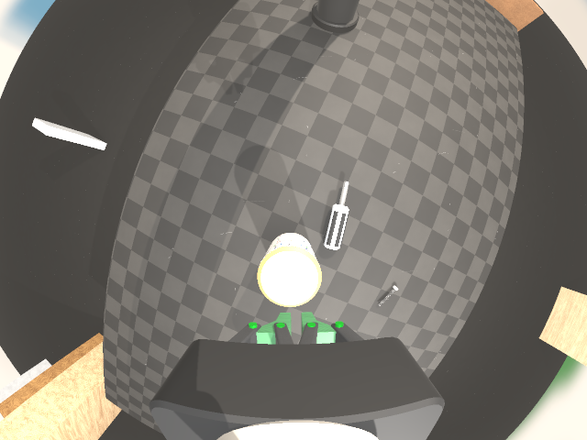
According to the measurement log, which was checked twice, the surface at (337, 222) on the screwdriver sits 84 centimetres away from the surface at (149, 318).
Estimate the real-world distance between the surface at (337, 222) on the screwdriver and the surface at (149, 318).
84 centimetres
